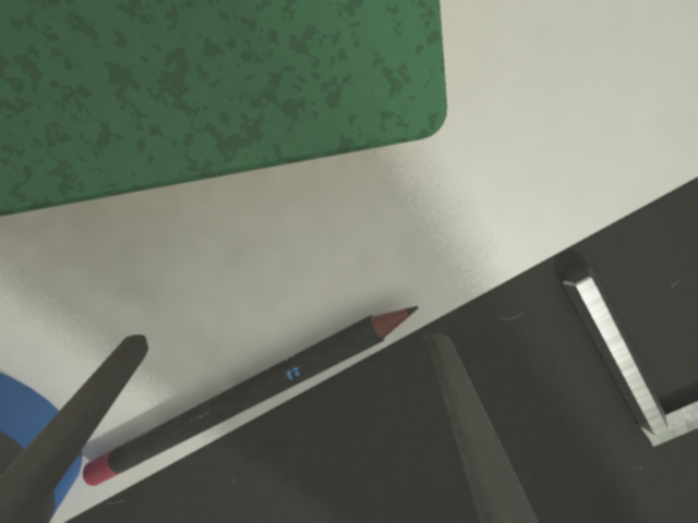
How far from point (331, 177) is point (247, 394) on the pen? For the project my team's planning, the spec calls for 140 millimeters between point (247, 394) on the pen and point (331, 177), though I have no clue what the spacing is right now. About 66 millimeters apart.
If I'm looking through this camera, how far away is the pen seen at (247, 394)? The depth is 121 millimeters.
